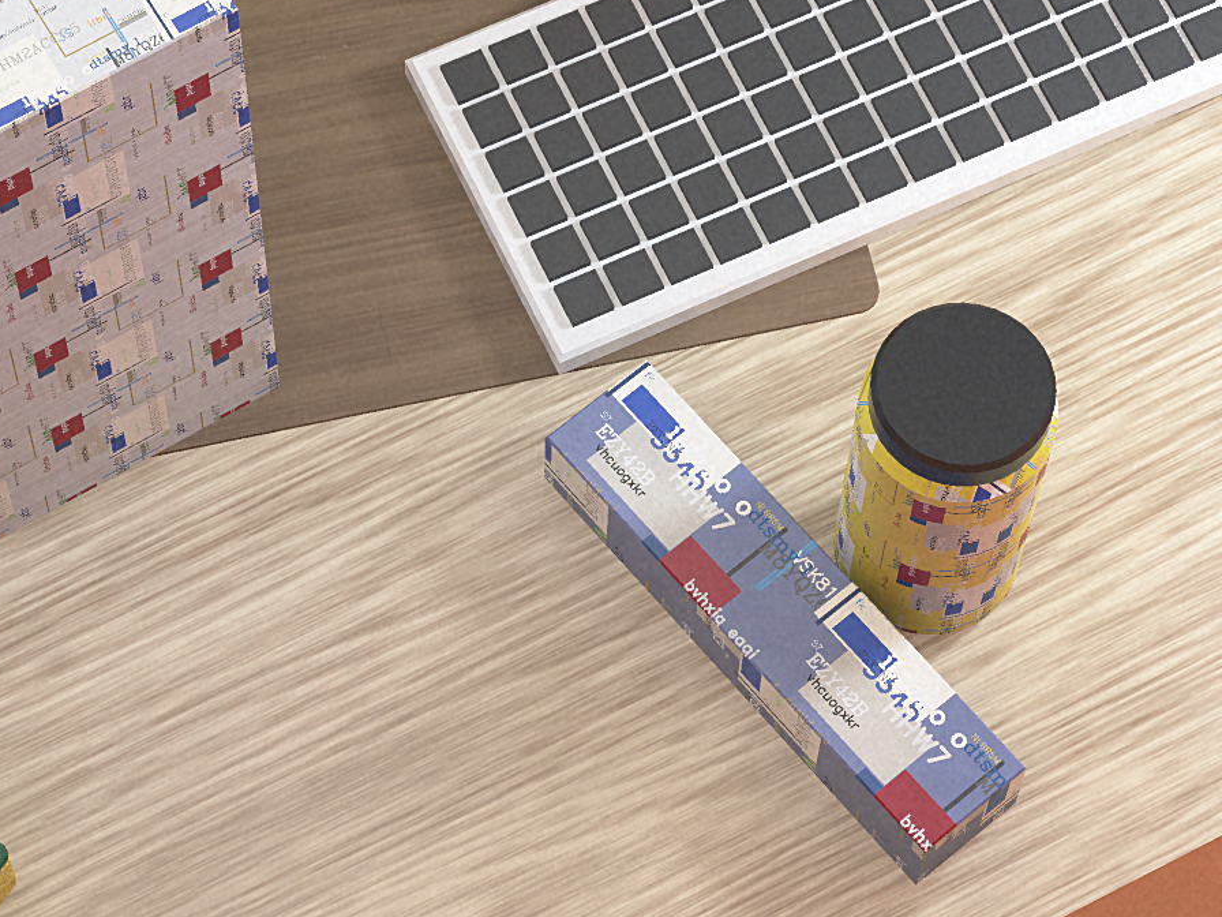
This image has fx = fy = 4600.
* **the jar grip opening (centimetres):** 6
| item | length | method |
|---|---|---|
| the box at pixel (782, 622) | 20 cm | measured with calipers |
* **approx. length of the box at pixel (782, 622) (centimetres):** 20
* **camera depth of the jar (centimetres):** 147
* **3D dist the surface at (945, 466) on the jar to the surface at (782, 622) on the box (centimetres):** 12
